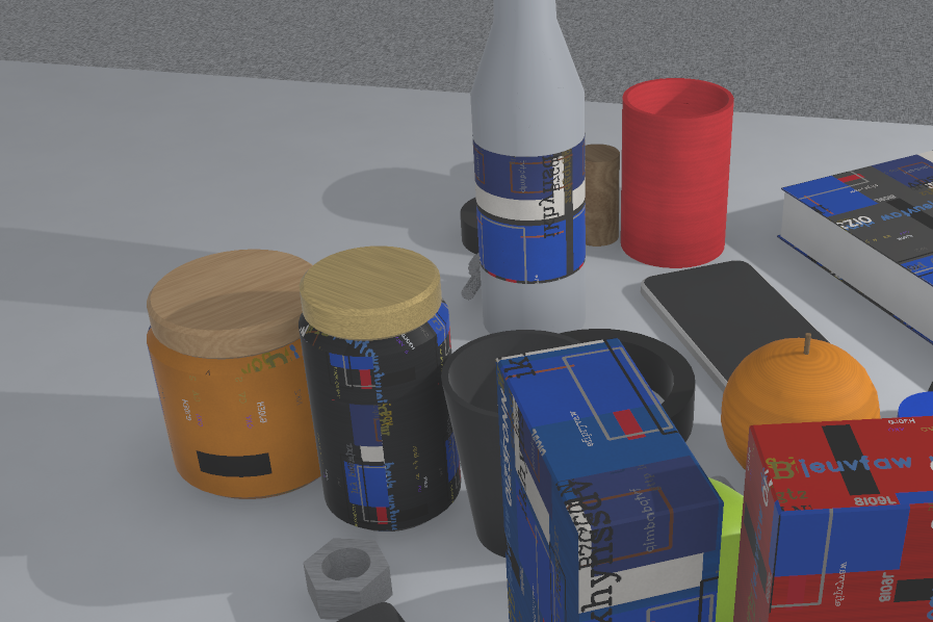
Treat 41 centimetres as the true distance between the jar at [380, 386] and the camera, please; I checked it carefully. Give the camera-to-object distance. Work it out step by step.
Depth = 41.0 cm (your figure)
There's nothing to calculate: the depth is 41.0 cm.
